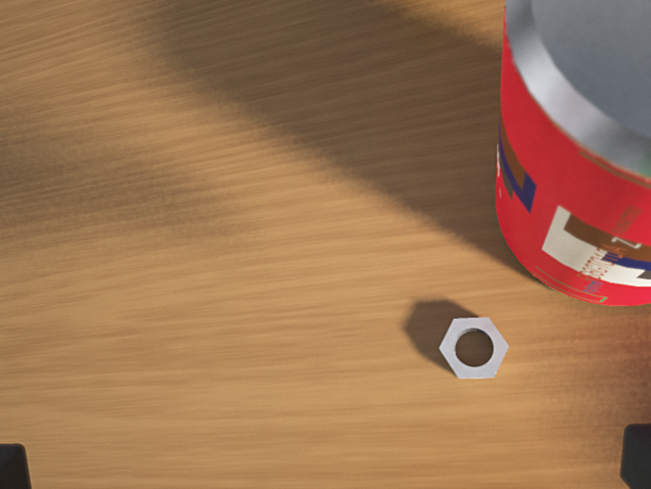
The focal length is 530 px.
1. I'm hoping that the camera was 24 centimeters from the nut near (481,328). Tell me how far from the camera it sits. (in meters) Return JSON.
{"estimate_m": 0.176}
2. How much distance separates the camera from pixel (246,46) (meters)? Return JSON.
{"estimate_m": 0.247}
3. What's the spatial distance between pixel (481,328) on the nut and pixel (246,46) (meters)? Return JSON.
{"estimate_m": 0.164}
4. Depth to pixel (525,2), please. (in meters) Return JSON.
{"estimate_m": 0.093}
